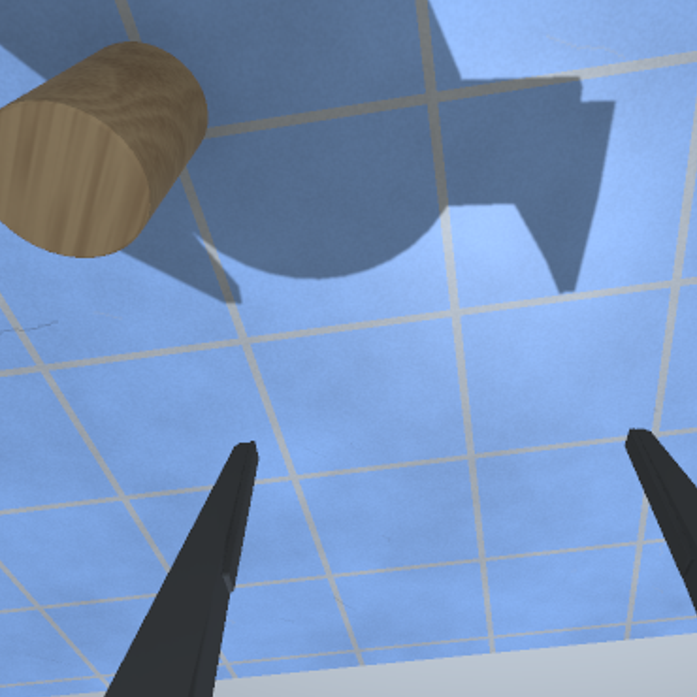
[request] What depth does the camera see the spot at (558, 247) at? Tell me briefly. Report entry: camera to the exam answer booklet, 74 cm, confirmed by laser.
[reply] That's 12.4 cm.
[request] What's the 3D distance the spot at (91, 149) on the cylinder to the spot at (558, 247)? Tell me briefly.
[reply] approx 9.2 cm
